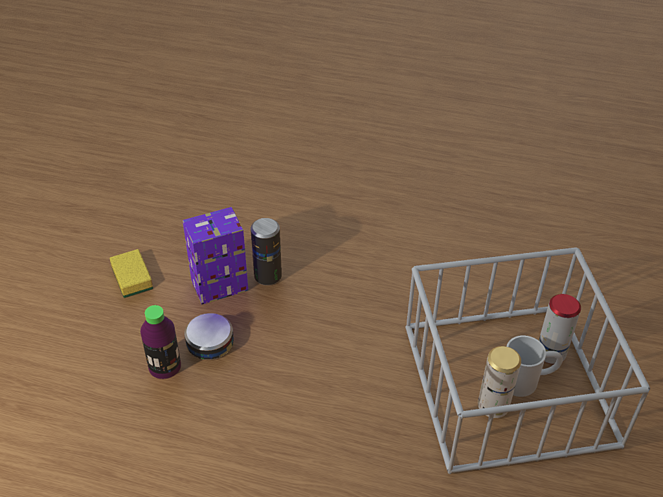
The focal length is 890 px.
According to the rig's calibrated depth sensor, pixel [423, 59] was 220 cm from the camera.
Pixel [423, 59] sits 220 cm from the camera.
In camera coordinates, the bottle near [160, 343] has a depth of 144 cm.
